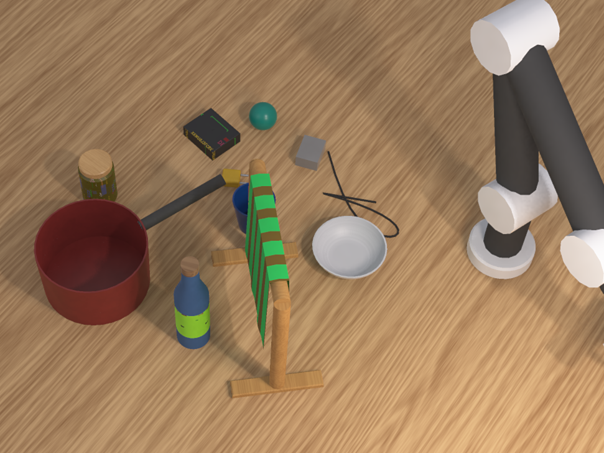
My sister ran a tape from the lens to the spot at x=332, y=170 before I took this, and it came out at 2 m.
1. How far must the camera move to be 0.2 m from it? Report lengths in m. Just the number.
1.8
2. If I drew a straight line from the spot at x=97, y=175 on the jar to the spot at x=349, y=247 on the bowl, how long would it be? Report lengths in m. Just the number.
0.41
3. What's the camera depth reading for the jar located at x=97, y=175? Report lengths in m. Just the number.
1.86
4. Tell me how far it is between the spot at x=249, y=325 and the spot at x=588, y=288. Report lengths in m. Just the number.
0.54
